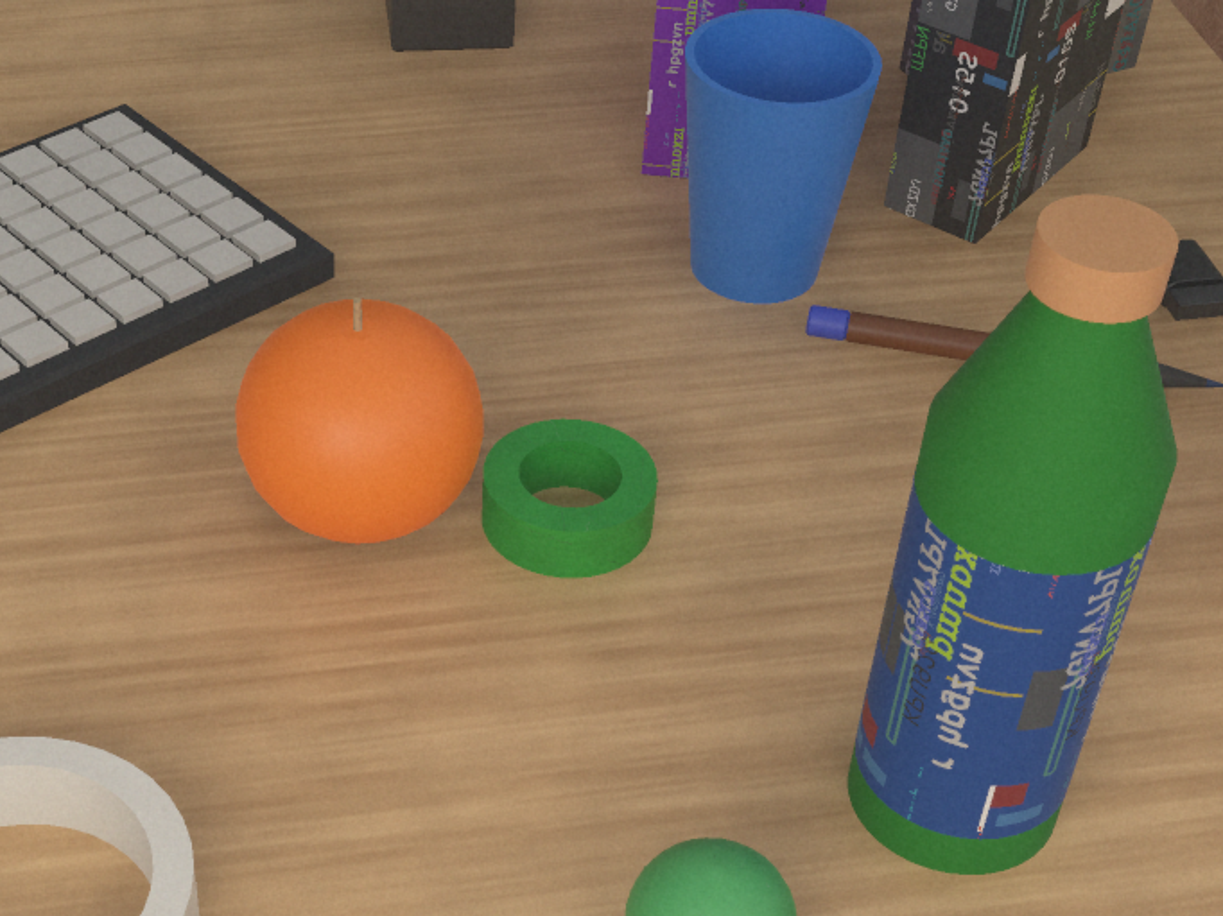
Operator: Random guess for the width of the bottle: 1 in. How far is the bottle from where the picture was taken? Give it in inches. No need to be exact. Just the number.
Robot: 19
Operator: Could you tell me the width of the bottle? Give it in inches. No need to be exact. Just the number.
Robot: 2
